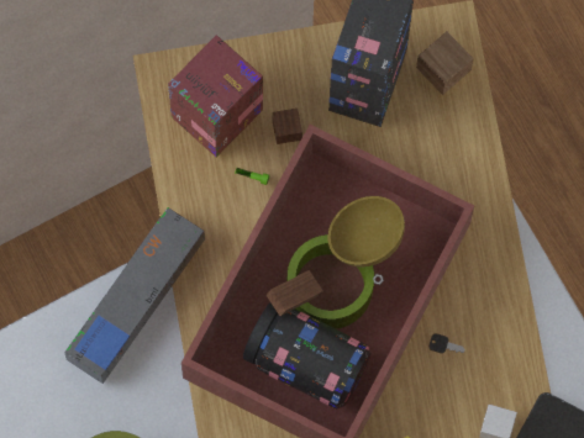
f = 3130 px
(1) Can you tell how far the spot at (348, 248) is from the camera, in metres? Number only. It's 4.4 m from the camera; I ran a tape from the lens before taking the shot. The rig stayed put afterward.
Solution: 4.4
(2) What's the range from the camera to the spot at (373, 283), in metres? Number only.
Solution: 4.39
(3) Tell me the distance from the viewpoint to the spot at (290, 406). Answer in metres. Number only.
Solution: 4.41
